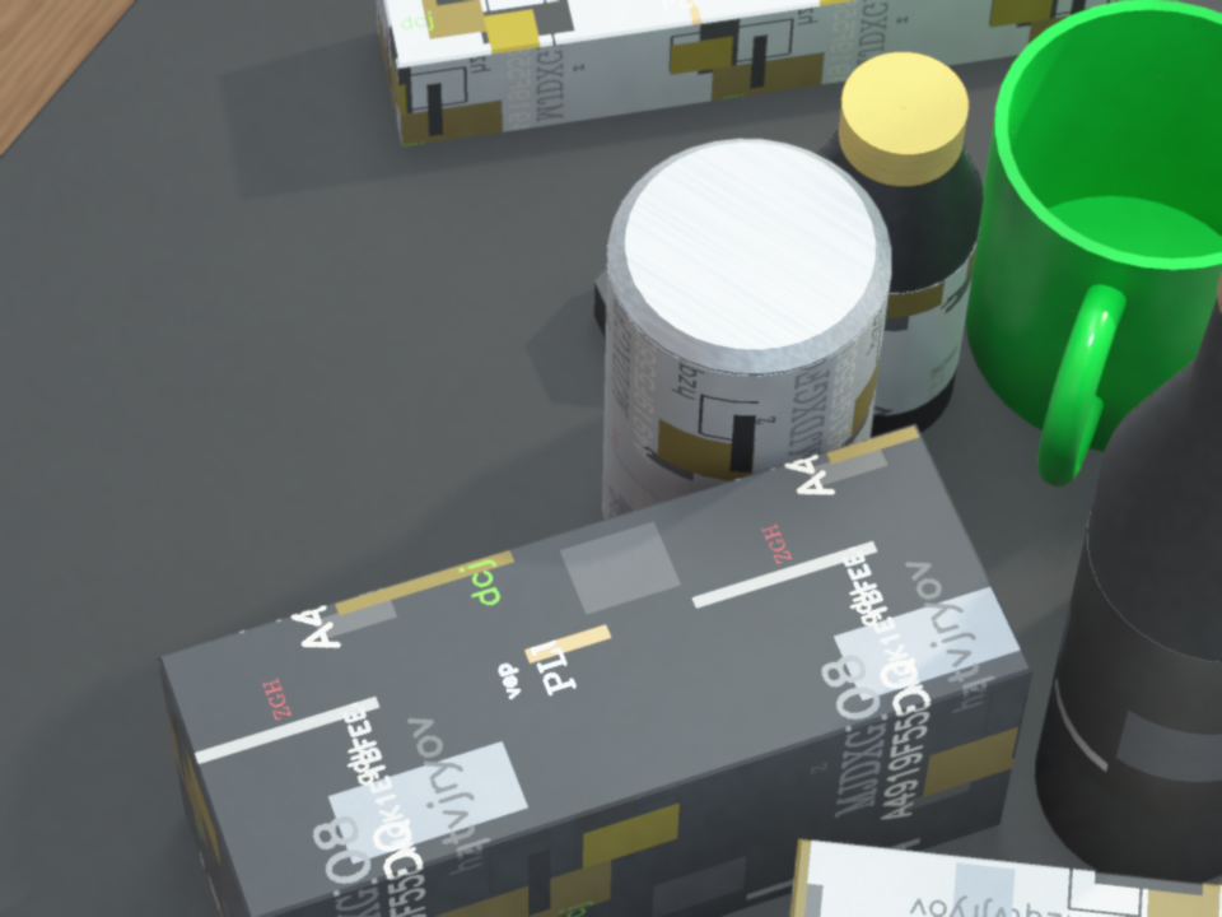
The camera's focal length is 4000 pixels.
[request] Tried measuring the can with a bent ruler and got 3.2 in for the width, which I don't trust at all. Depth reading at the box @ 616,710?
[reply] 35.8 in.
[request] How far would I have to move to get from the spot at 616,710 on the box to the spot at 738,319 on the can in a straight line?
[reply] 3.7 in.
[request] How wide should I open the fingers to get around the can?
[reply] 2.5 in.
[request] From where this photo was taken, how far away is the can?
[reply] 36.1 in.
